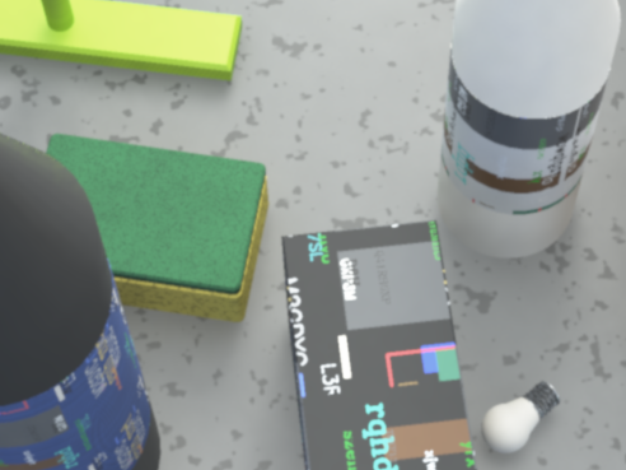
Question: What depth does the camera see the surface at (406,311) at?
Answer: Seen from the camera, the surface at (406,311) lies at a depth of 601 mm.

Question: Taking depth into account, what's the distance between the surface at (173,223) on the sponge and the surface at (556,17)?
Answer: From the surface at (173,223) on the sponge to the surface at (556,17) it is 194 mm.

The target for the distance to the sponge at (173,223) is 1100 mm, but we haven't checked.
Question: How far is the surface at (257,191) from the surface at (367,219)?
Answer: Taking depth into account, the surface at (257,191) and the surface at (367,219) are 57 mm apart.

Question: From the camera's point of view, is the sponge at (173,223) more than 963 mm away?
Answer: no

